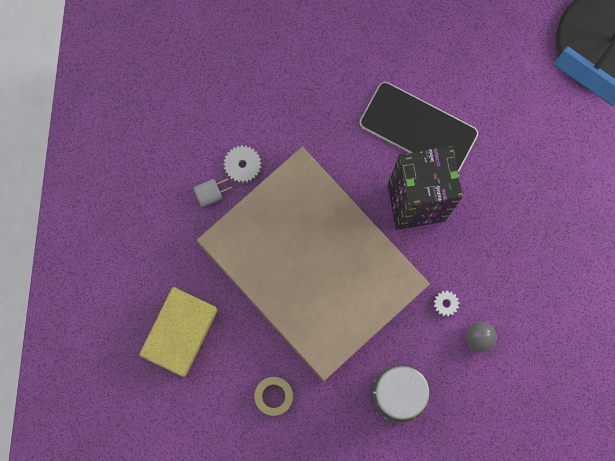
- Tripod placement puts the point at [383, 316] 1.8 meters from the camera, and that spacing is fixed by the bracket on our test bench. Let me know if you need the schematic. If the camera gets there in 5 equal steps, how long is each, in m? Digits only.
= 0.36
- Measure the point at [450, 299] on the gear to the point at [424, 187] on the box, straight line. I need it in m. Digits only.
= 0.23
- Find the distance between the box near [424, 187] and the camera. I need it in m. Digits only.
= 1.67
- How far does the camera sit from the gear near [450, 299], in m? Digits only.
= 1.84
